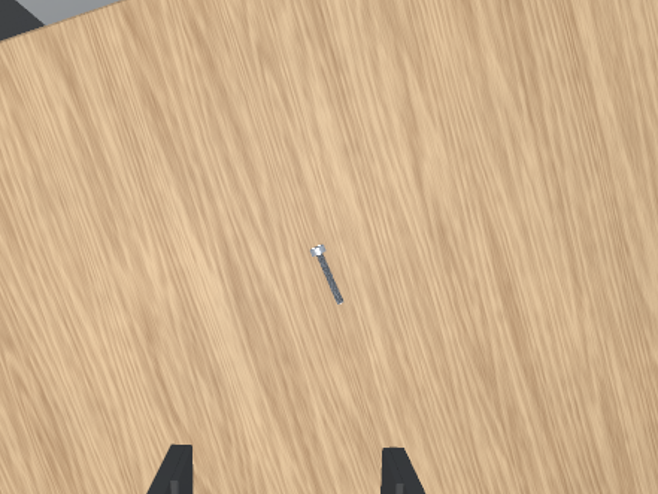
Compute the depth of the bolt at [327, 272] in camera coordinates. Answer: approx. 9.2 in
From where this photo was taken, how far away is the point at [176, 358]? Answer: approx. 9.2 in
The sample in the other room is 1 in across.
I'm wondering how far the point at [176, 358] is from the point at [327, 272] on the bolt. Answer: approx. 3.6 in
